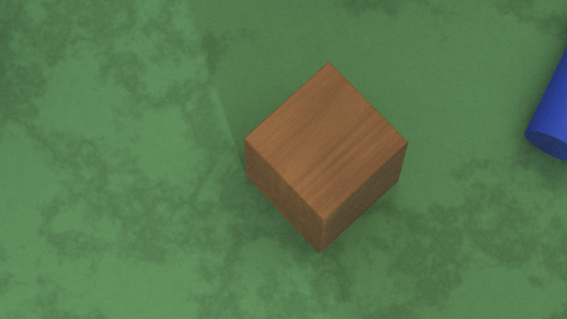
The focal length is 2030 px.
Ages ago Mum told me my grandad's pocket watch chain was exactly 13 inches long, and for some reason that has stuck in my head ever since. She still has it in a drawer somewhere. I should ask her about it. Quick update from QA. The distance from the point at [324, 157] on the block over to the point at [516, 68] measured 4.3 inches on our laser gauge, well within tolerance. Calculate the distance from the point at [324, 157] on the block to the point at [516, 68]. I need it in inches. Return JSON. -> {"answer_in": 4.3}
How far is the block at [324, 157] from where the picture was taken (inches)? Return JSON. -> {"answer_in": 28}
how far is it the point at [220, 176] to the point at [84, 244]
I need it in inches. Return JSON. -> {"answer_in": 2.3}
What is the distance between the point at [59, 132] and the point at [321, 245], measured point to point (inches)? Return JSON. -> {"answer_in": 4.4}
